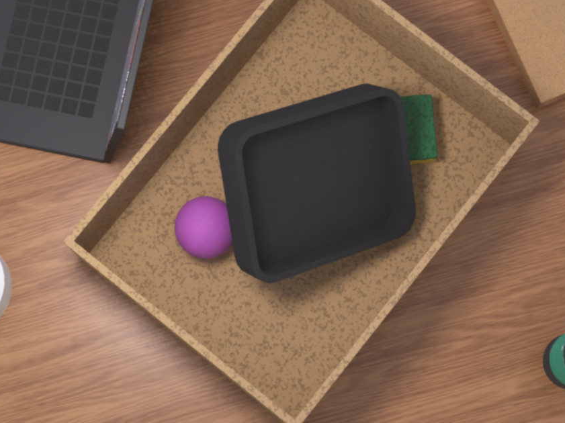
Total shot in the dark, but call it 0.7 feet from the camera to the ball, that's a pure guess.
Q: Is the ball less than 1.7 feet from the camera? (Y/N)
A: N
